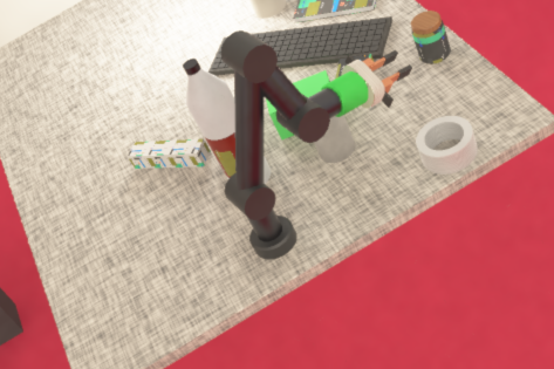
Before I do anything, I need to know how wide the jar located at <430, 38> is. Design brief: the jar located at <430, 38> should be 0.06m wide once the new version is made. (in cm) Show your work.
Distance ≈ 195.4 cm
Opposite edges: (414, 42), (446, 32)
Span in pixels = √((446 − 414)² + (42 − 32)²) = 34 px
Focal length ≈ 950 px
True span = distance × span in pixels / focal length = 195.4 × 34 / 950 = 7.0 cm
